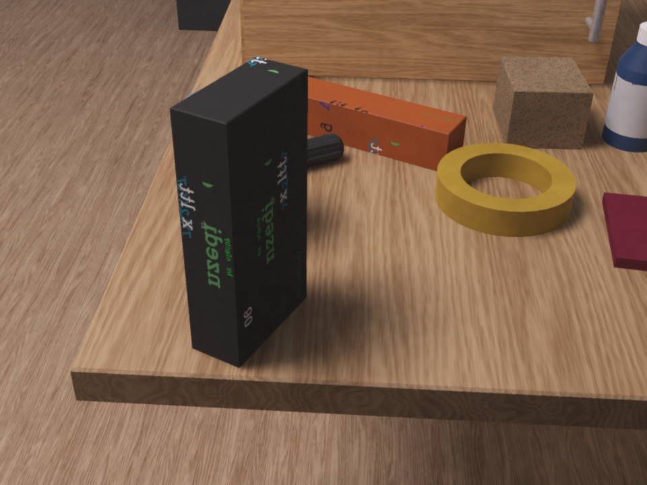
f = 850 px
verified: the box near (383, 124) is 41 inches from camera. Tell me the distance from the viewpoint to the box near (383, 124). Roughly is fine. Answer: 41 inches
